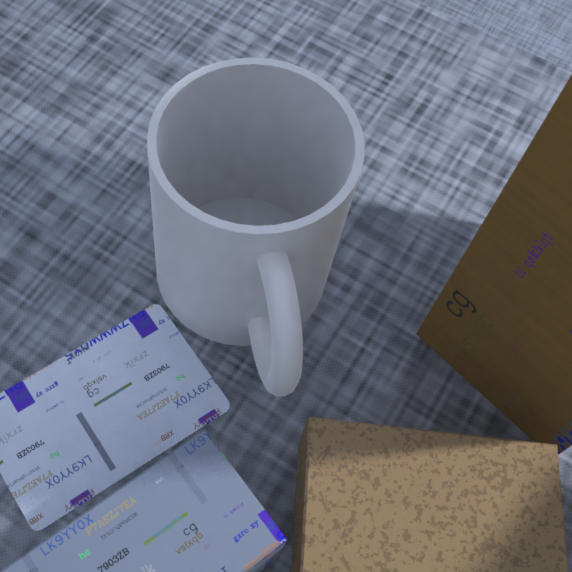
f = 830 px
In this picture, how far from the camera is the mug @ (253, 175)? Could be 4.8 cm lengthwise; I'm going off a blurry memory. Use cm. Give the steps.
Actual span: about 10.9 cm
Edges: (199, 334), (280, 61)
Apparent span = sqrt((280 - 199)^2 + (334 - 61)^2) = 285 px
Distance = focal length * actual span / apparent span = 830 * 10.9 / 285 = 31.7 cm
